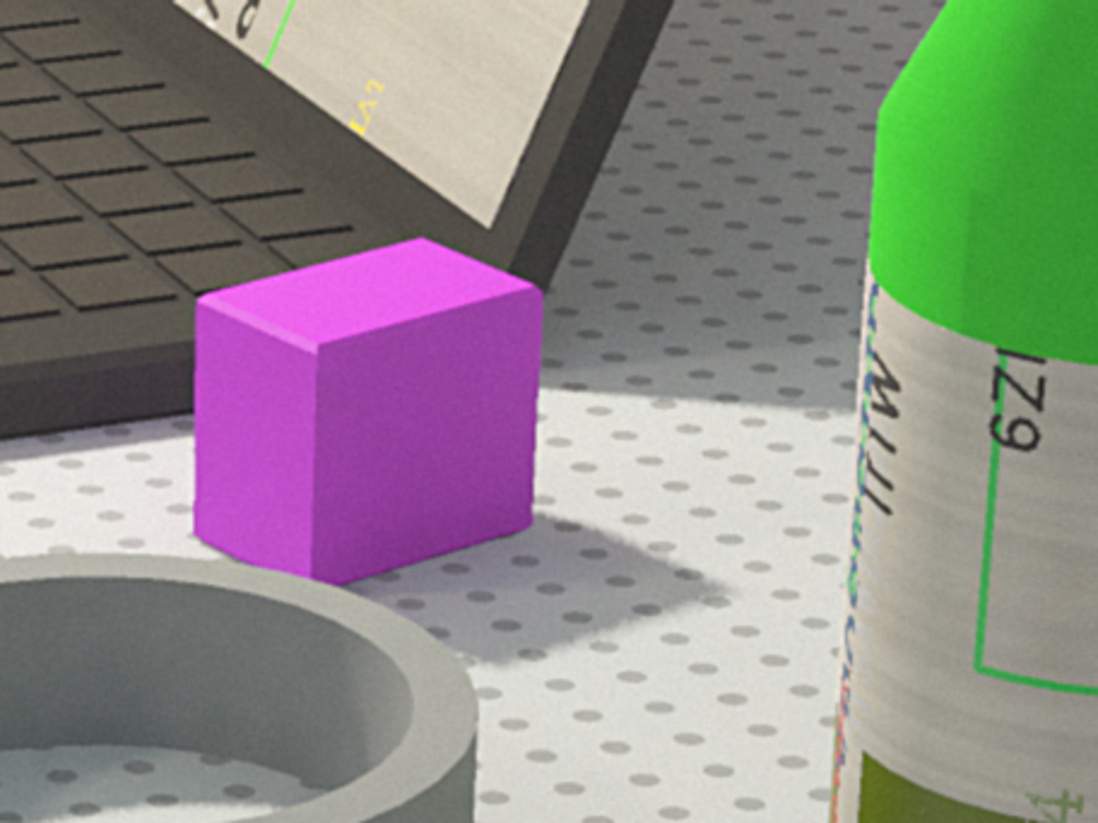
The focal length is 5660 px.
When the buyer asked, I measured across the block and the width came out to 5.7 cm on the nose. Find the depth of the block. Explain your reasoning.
Real size = 5.7 cm (given)
Edge pixels: (197, 409), (536, 415)
Size in the image = √((536 − 197)² + (415 − 409)²) = 339 px
Distance = focal length × real size ÷ size in the image = 5660 × 5.7 ÷ 339 = 95.2 cm
